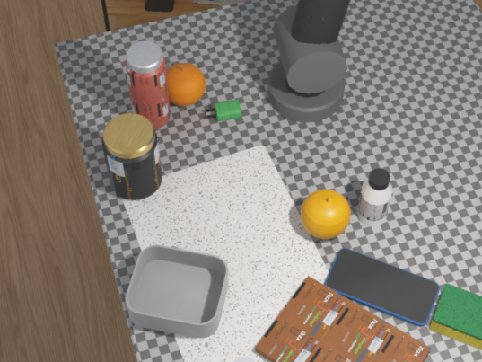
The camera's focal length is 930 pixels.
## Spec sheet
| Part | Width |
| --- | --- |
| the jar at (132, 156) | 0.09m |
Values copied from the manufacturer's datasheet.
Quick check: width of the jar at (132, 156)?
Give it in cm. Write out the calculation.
Real size ≈ 9.0 cm, as given
There's nothing to calculate: the width is 9.0 cm.
